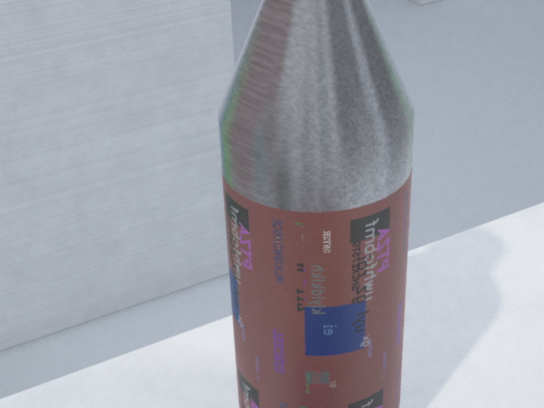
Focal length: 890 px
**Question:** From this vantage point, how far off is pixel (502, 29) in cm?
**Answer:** about 269.9 centimetres

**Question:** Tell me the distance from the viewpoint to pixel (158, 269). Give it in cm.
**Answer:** about 156.3 centimetres

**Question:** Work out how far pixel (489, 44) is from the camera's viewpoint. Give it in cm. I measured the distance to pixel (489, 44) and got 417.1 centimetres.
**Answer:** 417.1 centimetres

